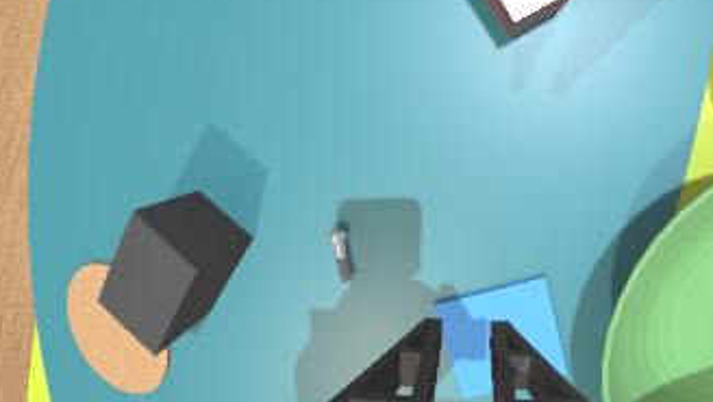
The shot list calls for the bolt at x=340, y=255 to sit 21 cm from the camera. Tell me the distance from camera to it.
approximately 24.3 cm
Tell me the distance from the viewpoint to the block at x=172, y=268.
approximately 20.8 cm
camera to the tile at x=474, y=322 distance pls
approximately 23.6 cm
